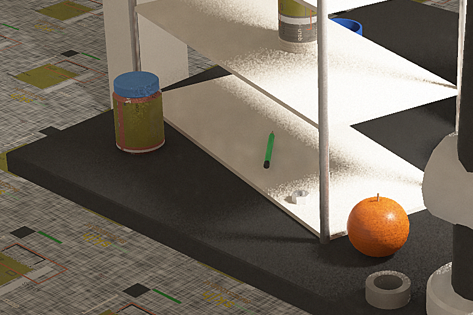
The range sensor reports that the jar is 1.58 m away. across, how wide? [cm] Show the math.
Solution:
Depth = 158.0 cm, as given
Edge pixels: (114, 114), (162, 111)
Apparent span = √((162 - 114)² + (114 - 111)²) = 48 px
Focal length ≈ 1410 px
Actual span = depth × apparent span / focal length = 158.0 × 48 / 1410 = 5.4 cm
